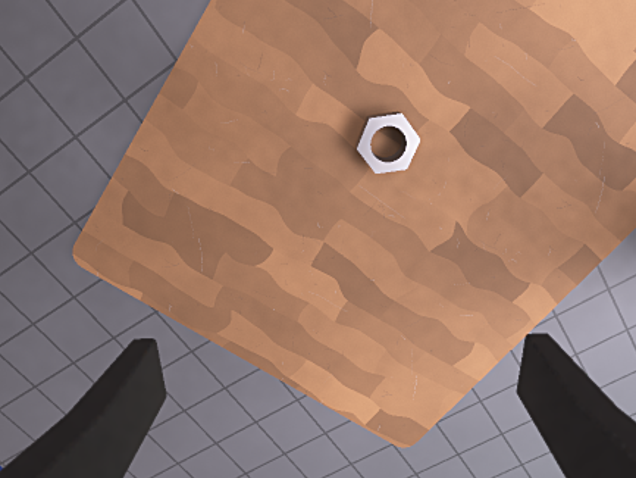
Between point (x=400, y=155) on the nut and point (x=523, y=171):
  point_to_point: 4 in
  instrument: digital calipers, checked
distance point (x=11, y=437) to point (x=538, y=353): 19.8 in.
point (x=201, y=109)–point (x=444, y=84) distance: 7 in.
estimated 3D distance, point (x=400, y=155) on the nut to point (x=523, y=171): 4 in.
